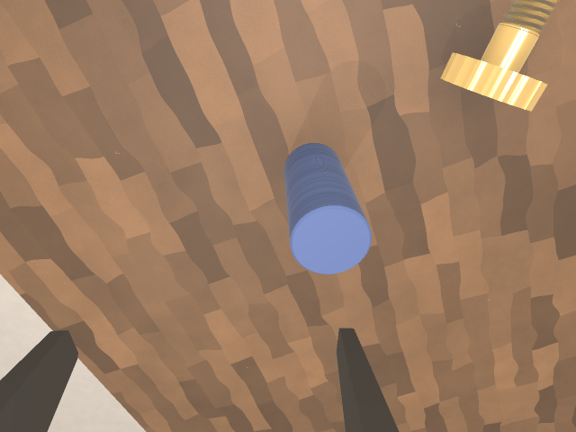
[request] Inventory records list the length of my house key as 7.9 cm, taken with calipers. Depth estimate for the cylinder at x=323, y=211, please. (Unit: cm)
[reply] about 16 cm
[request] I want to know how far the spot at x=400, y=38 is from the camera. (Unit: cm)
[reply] about 20.6 cm
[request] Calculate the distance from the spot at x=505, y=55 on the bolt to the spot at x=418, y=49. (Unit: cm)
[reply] about 4.5 cm
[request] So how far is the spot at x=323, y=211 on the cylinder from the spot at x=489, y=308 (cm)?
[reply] about 22.2 cm
